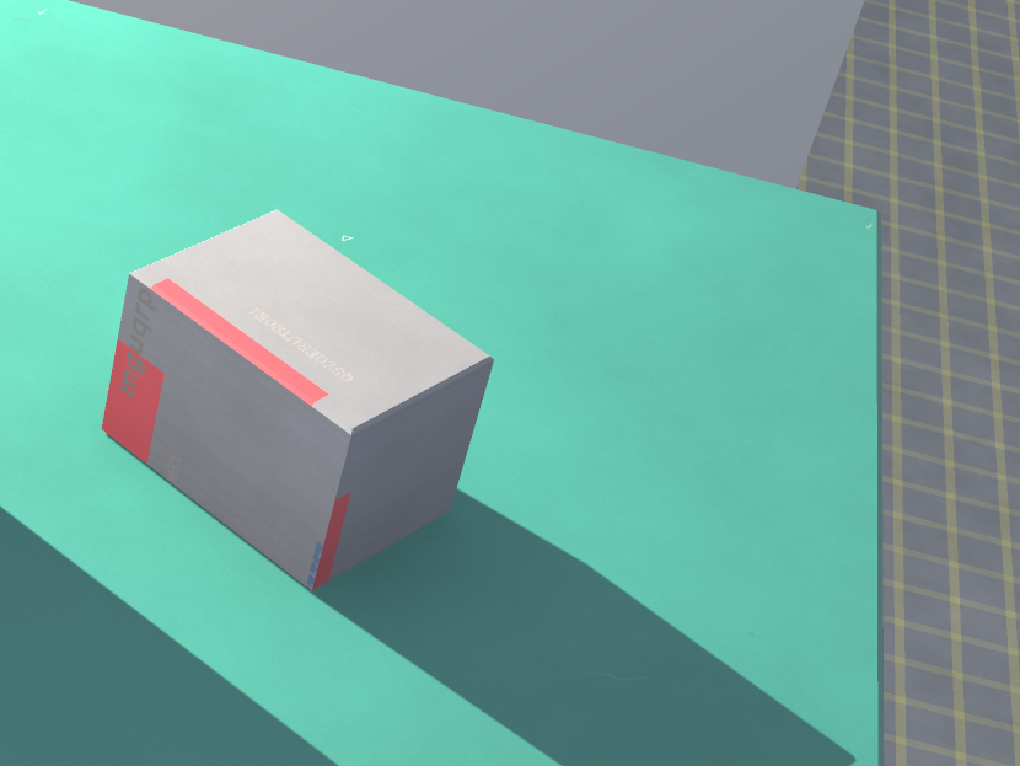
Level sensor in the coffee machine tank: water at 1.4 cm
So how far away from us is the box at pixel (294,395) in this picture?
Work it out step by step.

Actual size: about 8.7 cm
Edges: (128, 284), (450, 507)
Apparent size = sqrt((450 - 128)^2 + (507 - 284)^2) = 392 px
Focal length: about 2640 px
Depth = focal length * actual size / apparent size = 2640 * 8.7 / 392 = 58.6 cm
